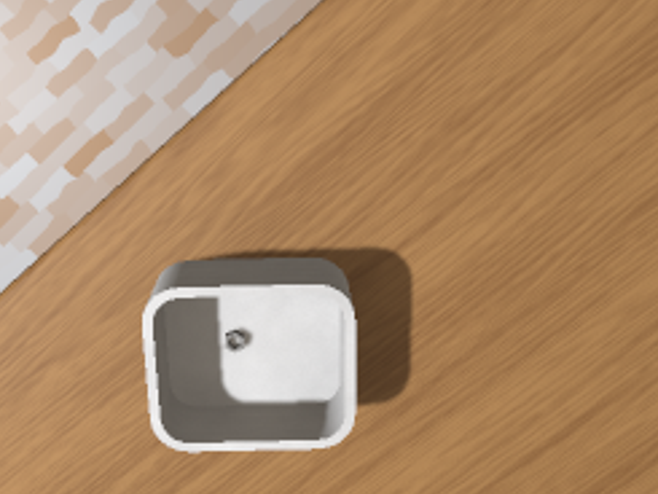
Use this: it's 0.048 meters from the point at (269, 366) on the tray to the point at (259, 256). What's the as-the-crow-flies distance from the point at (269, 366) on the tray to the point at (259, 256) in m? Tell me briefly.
0.048 meters, as you mentioned.
